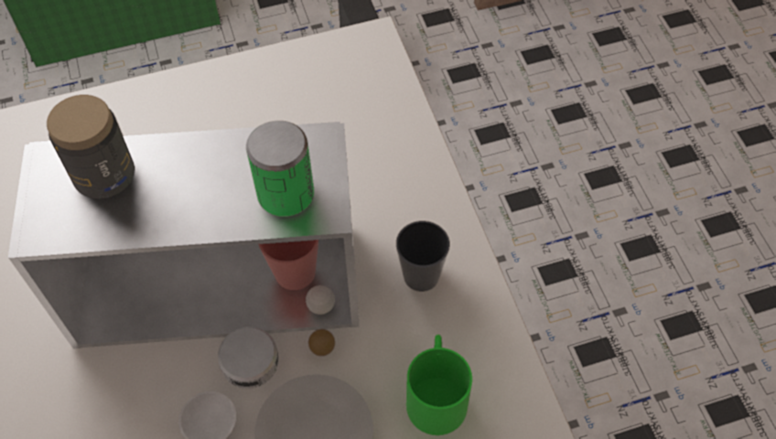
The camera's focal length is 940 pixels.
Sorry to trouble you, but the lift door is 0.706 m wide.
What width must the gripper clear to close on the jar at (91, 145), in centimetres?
8 cm
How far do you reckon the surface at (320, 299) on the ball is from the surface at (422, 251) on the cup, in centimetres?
17.9 cm
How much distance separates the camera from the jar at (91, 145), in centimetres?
111.5 cm
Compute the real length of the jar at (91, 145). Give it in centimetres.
13.4 cm
